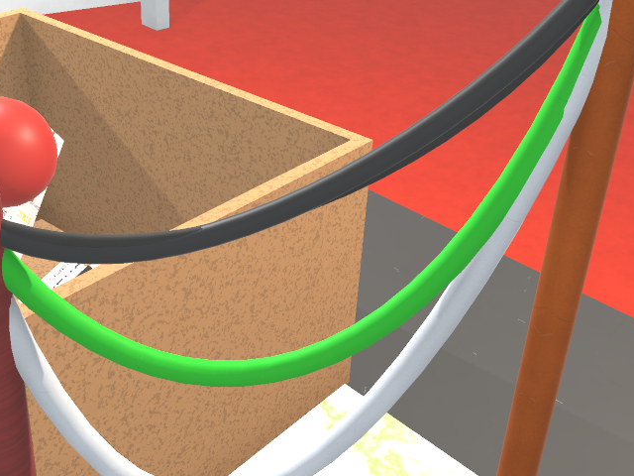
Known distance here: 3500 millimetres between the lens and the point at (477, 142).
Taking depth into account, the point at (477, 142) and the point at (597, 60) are 3220 millimetres apart.
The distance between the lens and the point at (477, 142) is 3500 millimetres.
